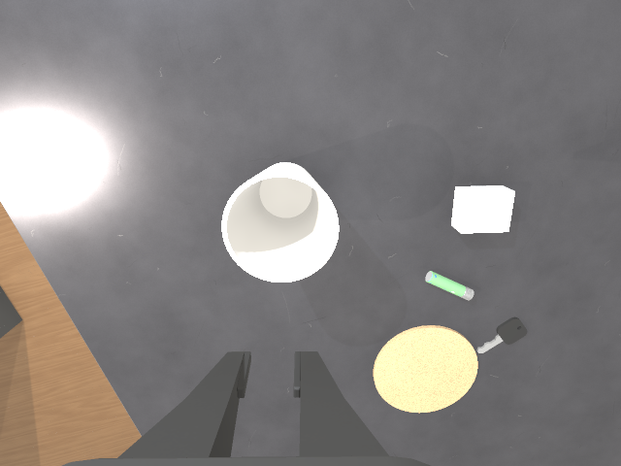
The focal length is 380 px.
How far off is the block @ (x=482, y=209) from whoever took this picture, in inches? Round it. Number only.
12
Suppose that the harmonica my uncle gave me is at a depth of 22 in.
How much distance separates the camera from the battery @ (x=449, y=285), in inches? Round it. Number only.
13
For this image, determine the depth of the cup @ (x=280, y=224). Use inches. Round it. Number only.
12
